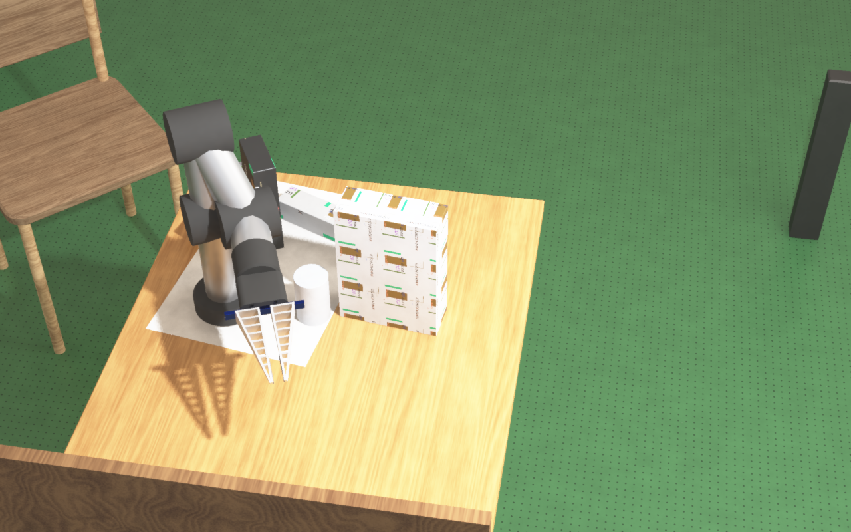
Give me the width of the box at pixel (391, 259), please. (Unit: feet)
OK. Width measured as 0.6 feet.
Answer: 0.6
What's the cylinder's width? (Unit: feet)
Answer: 0.2
